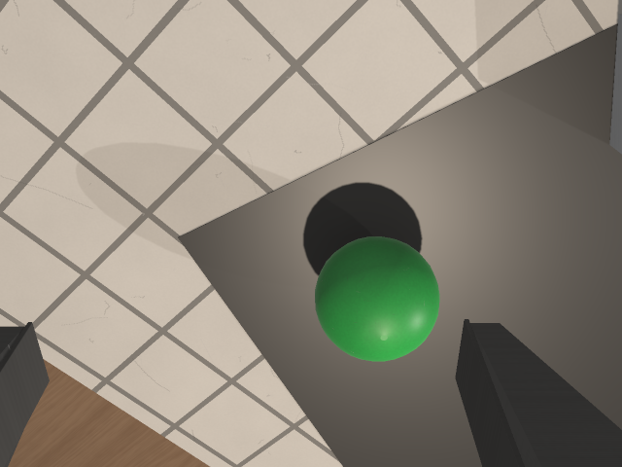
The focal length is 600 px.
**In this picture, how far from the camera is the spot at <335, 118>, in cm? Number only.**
20

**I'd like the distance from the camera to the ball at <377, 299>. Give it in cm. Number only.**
19

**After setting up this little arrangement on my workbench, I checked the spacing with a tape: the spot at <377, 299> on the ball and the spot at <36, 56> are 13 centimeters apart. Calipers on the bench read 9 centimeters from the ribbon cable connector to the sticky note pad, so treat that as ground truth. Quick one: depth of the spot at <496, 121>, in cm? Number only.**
20

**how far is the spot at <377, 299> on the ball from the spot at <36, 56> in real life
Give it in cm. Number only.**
13

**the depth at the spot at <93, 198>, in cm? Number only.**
21

